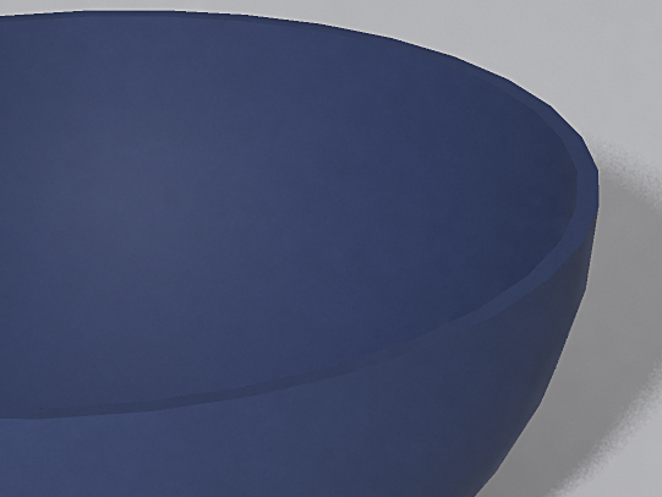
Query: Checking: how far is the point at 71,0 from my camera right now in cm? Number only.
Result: 78.5
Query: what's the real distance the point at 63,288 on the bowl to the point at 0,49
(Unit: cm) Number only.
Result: 3.9
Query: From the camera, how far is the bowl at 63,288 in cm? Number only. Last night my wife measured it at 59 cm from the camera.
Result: 59
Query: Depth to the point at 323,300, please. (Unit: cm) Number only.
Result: 58
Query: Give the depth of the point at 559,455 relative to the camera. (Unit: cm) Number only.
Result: 57.8
